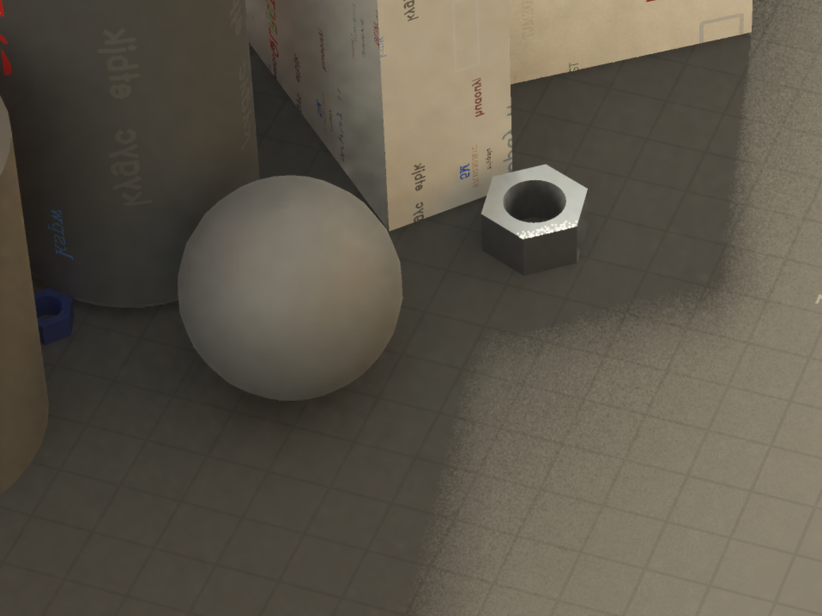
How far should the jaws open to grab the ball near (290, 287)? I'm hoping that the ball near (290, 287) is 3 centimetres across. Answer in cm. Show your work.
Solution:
Depth ≈ 99.8 cm
Edges: (210, 208), (369, 367)
Size in the image = sqrt((369 - 210)^2 + (367 - 208)^2) = 225 px
Focal length ≈ 4000 px
Actual size = depth * size in the image / focal length = 99.8 * 225 / 4000 = 5.6 cm
